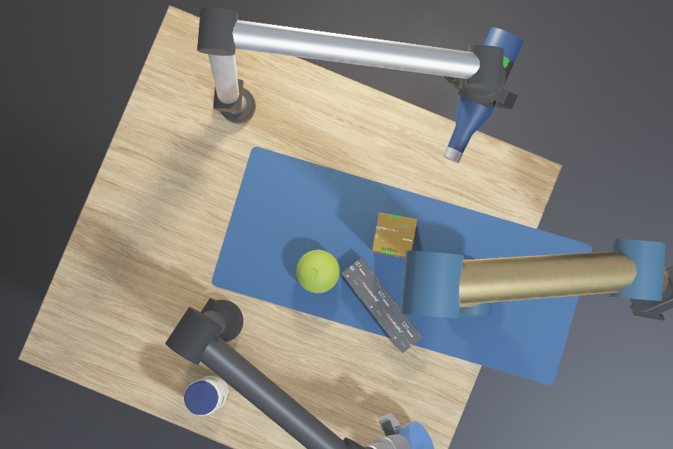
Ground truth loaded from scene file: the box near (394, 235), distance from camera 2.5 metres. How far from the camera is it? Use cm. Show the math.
Distance from the camera = 250.0 cm (as stated)
So the depth is 250.0 cm.
